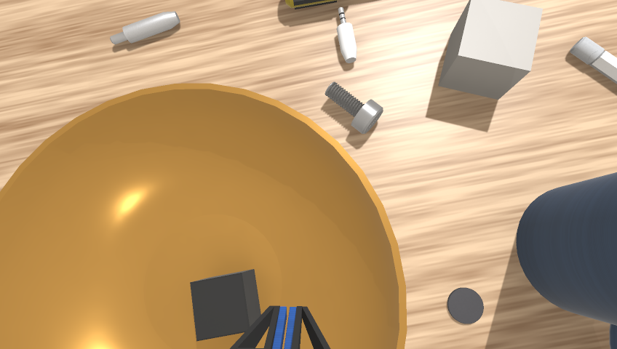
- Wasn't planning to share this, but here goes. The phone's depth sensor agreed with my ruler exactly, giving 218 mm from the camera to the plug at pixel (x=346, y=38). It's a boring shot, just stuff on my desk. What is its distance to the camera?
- 218 mm
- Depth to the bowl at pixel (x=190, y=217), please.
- approximately 209 mm
